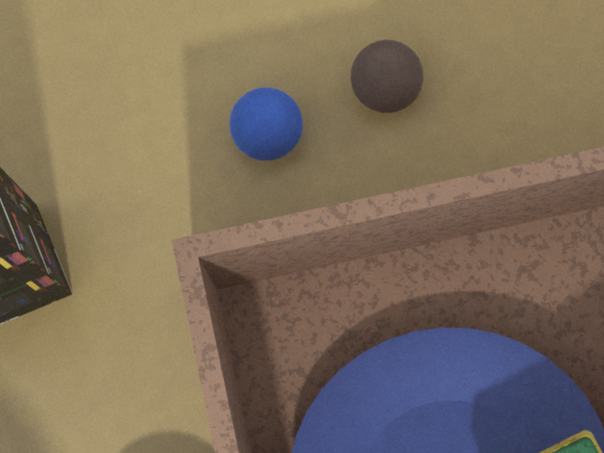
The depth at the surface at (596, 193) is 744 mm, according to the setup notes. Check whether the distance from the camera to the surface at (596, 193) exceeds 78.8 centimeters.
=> Nope.
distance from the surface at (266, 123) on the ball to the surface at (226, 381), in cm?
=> 12.2 centimeters.
